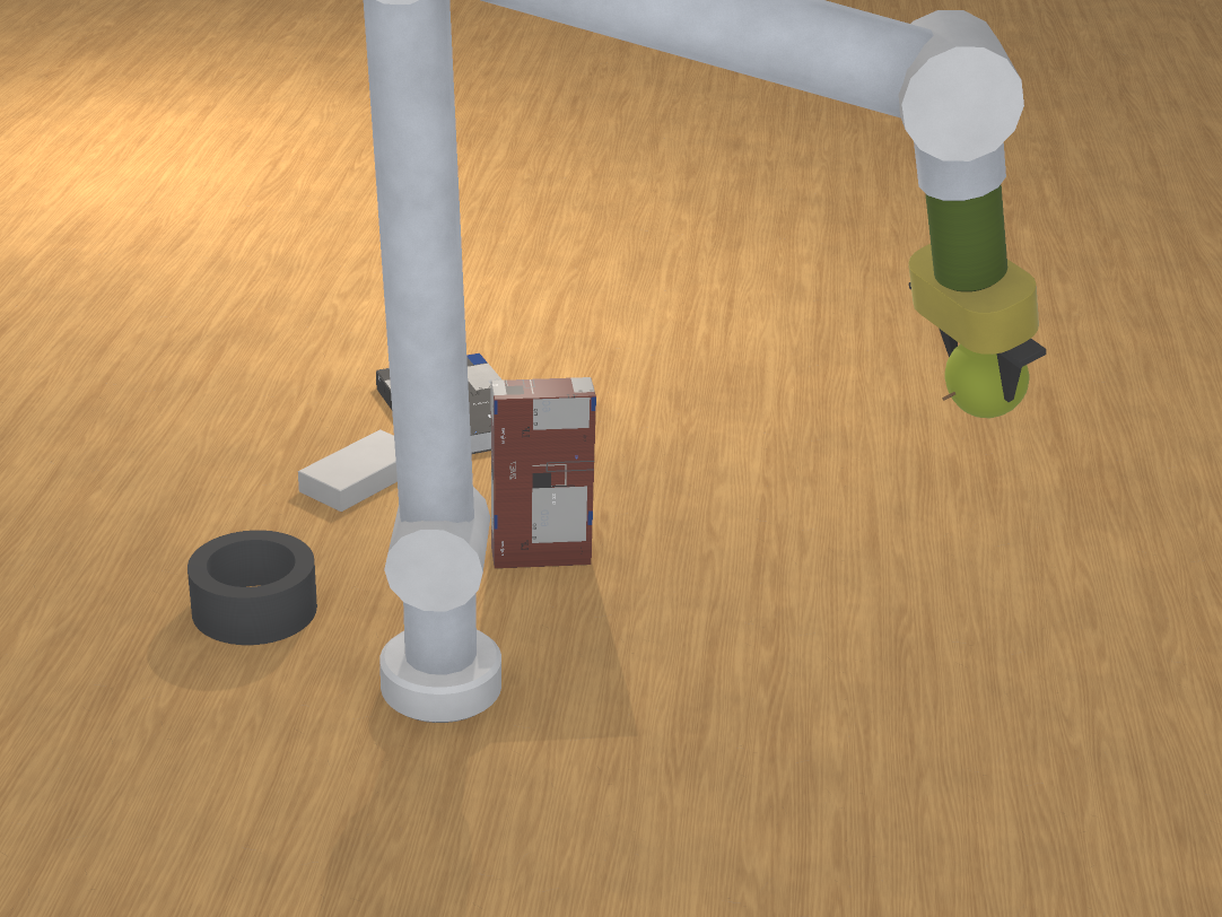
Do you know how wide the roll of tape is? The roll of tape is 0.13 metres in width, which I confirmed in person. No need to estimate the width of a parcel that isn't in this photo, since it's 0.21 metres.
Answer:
0.13 metres wide.
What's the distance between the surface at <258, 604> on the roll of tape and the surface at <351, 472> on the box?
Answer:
It comes to 0.32 metres.
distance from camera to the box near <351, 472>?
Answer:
The camera is 2.21 metres from the box near <351, 472>.
